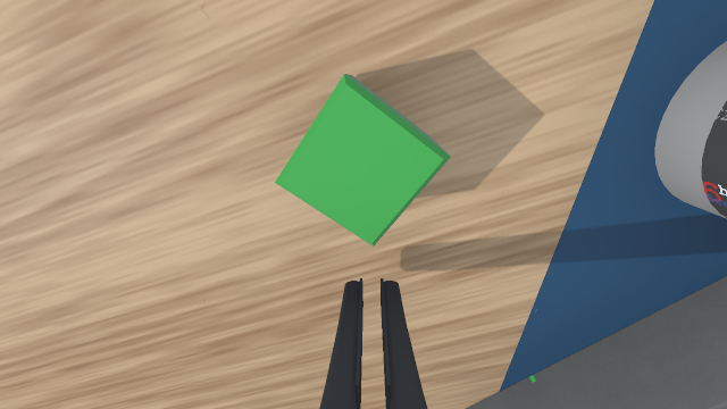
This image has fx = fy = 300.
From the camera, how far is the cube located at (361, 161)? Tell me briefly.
Its depth is about 7 centimeters.

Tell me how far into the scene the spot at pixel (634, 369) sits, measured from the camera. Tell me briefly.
The depth is 11.3 centimeters.

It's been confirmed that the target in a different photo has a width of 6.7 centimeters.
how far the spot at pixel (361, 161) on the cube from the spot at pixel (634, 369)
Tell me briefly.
That's roughly 13.3 centimeters.

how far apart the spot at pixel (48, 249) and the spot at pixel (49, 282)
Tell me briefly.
Roughly 1.7 centimeters.

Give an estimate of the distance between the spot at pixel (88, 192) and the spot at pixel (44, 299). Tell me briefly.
roughly 6.2 centimeters

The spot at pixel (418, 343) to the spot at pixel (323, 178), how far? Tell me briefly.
Somewhere around 9.8 centimeters.

